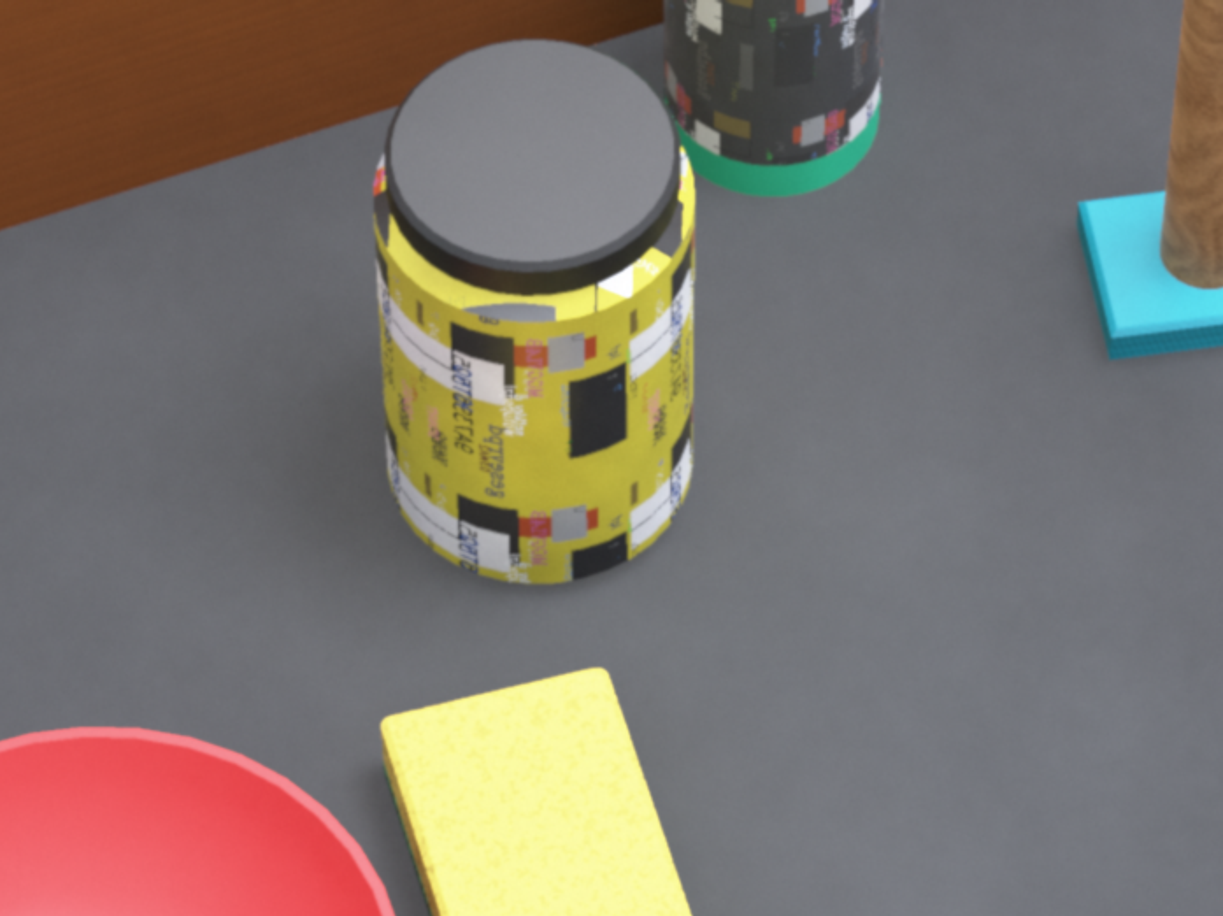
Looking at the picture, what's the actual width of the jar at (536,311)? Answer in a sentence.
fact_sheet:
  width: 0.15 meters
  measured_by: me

I'll go with the given 0.15 meters.

